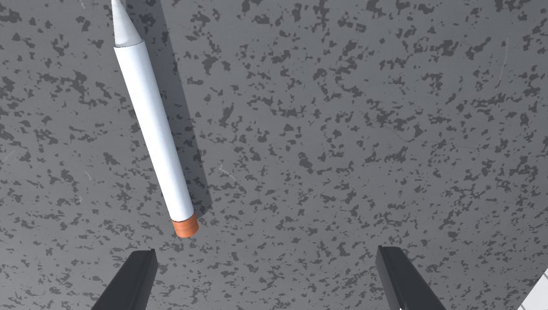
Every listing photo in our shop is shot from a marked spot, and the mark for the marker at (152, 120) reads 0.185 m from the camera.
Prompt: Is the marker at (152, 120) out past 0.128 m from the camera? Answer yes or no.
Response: yes

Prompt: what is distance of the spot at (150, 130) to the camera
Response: The range from the camera to the spot at (150, 130) is 0.187 m.

